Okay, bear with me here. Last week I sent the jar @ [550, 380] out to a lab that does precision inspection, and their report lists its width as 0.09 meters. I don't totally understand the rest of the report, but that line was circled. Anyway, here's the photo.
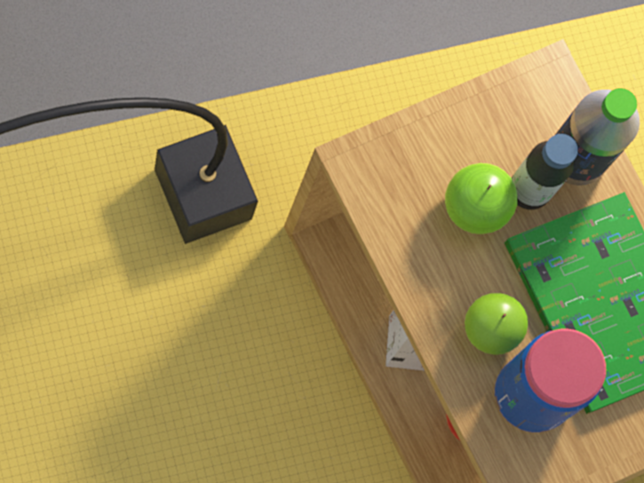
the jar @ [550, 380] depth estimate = 2.05 meters
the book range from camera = 2.22 meters
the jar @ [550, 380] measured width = 0.09 meters
